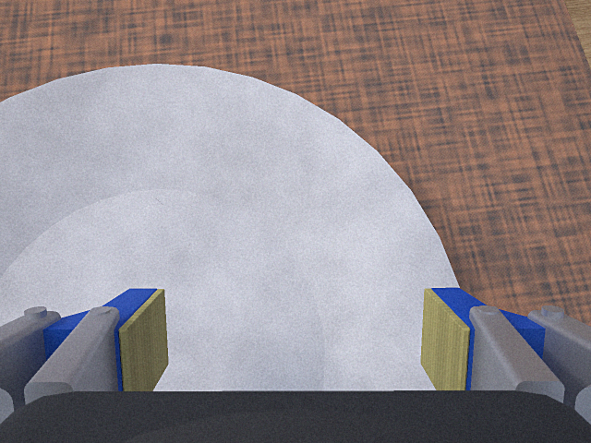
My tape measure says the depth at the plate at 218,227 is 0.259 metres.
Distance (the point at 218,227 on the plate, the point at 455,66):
0.2 metres
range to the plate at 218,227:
0.259 metres
